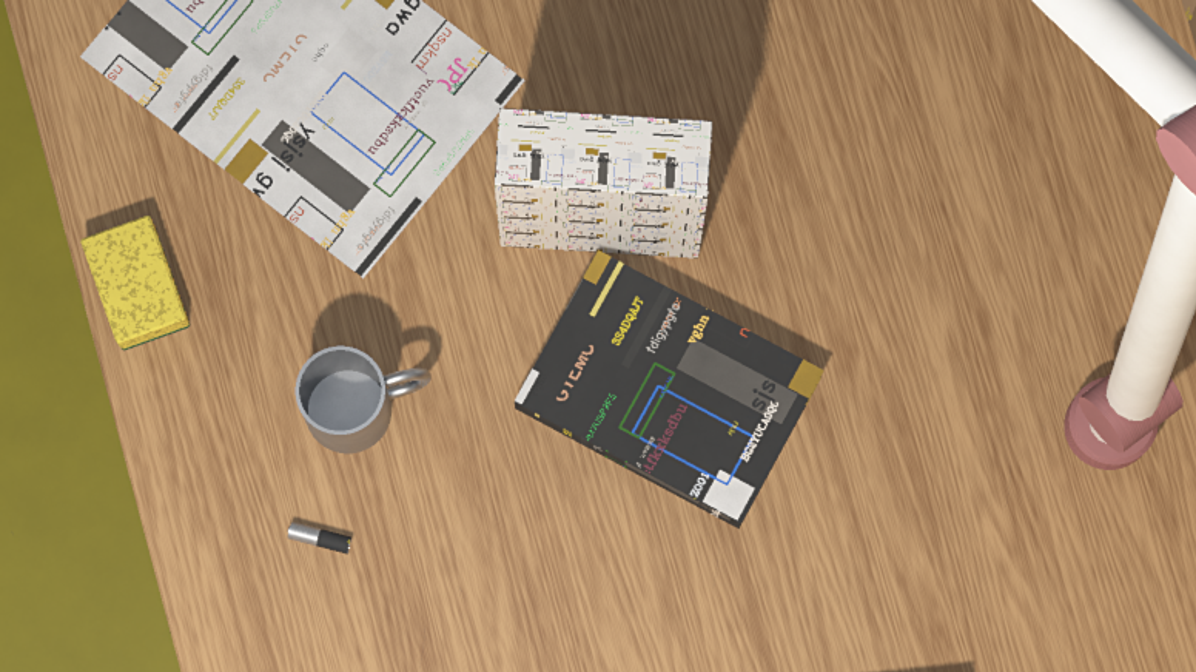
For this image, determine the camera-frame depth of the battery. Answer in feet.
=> 8.5 feet
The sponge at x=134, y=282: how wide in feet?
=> 0.2 feet
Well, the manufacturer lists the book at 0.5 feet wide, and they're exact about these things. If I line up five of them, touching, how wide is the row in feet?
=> 2.5 feet
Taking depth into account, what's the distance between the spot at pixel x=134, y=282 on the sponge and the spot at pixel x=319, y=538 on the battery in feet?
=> 0.9 feet
